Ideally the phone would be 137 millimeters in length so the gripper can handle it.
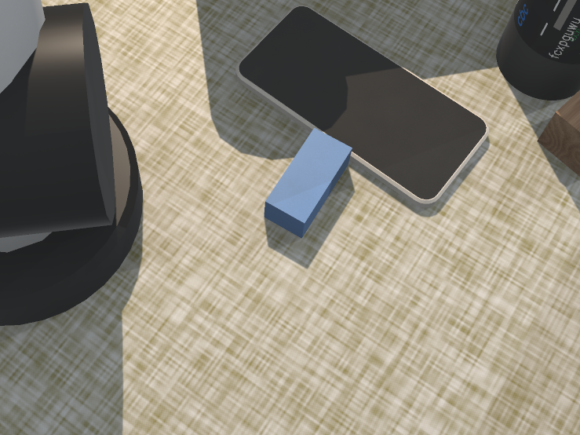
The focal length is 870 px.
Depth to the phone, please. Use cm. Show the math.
True span ≈ 14.7 cm
Endpoints: (266, 34), (461, 170)
Span in pixels = √((461 - 266)² + (170 - 34)²) = 238 px
Depth = focal length · true span / span in pixels = 870 · 14.7 / 238 = 53.7 cm
